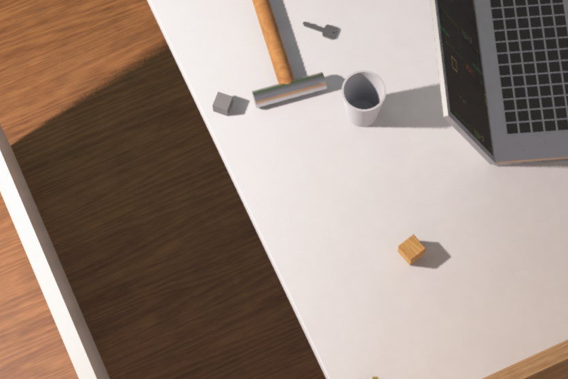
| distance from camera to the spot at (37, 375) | 2.9 metres. |
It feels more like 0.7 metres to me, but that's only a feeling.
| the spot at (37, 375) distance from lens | 2.9 metres. |
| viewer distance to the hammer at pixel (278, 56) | 2.4 metres. |
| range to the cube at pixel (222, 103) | 2.3 metres. |
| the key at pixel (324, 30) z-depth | 2.4 metres. |
